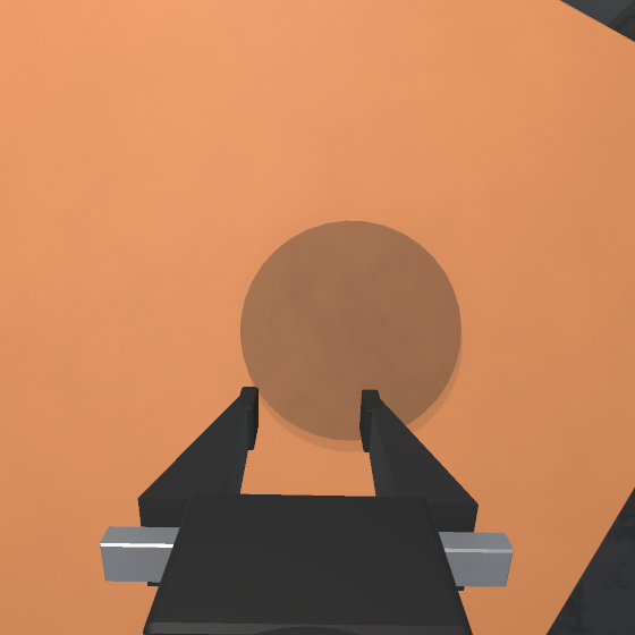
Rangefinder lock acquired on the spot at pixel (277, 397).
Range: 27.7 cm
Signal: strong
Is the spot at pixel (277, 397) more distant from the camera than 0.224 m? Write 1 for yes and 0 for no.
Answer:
1
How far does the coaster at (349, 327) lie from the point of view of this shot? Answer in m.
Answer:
0.274
